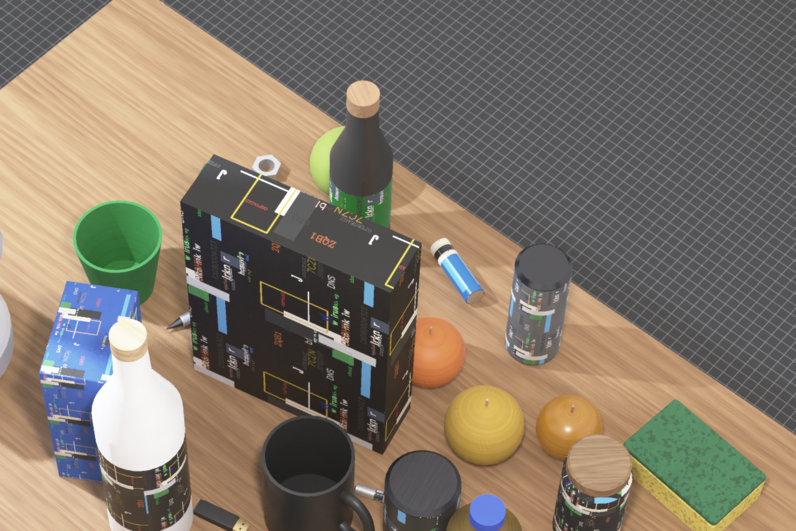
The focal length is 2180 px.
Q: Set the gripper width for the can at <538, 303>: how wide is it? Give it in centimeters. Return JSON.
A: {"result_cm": 5}
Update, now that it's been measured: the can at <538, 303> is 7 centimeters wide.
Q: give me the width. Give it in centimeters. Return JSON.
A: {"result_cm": 7}
